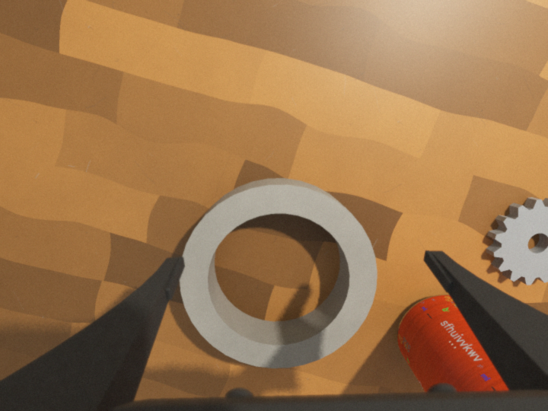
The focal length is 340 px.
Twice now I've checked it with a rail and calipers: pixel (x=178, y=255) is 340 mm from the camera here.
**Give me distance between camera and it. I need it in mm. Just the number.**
340

